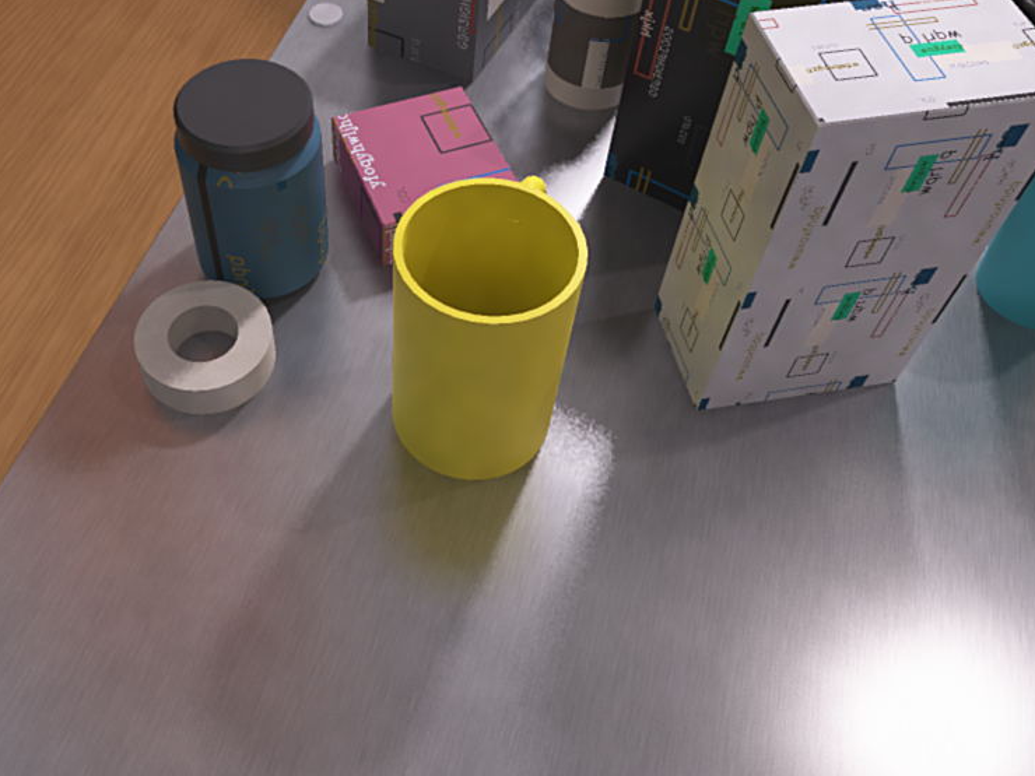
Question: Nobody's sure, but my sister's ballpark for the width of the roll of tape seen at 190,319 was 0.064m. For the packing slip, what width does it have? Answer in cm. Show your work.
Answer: Depth ≈ 47.1 cm
Opposite edges: (140, 367), (271, 327)
Span in pixels = √((271 - 140)² + (367 - 327)²) = 137 px
Focal length ≈ 1060 px
Physical span = depth · span in pixels / focal length = 47.1 · 137 / 1060 = 6.1 cm
